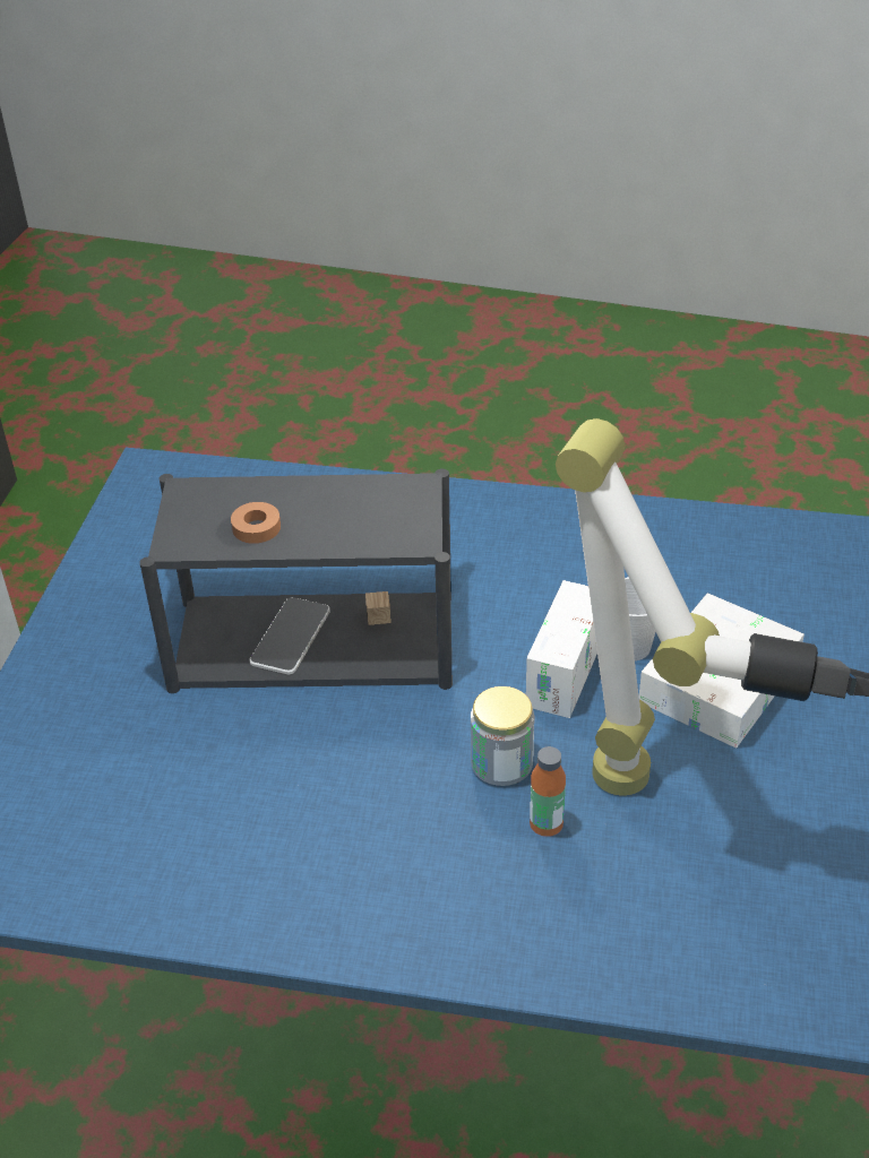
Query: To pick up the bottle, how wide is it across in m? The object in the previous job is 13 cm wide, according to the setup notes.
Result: 0.04 m
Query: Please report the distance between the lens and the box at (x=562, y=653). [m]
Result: 2.03 m
